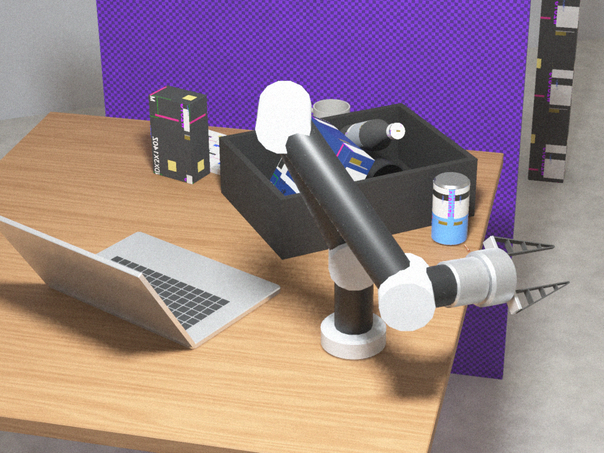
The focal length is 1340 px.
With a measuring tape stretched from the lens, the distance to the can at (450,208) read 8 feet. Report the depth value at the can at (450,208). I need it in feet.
8
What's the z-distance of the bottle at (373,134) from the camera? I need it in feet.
8.4
